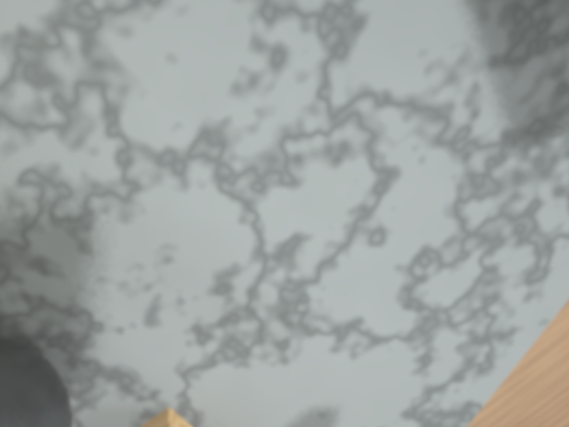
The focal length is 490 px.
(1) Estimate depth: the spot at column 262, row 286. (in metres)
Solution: 0.12 metres
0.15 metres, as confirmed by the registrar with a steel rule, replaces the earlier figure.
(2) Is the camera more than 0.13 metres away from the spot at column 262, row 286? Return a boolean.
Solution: True
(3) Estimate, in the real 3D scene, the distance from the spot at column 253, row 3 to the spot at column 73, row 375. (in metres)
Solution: 0.12 metres
